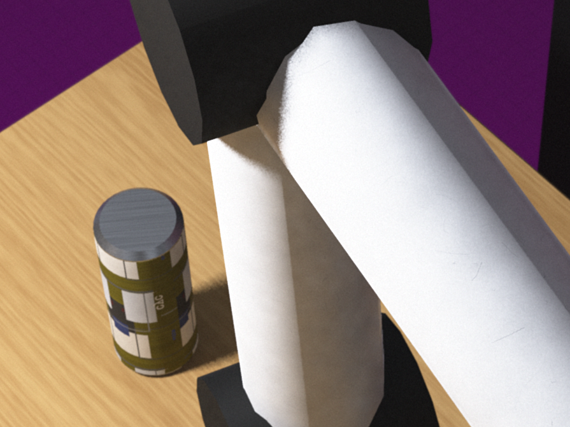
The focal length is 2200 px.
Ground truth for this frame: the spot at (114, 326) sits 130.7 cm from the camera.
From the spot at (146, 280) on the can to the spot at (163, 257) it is 2 cm.
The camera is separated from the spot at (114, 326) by 130.7 cm.
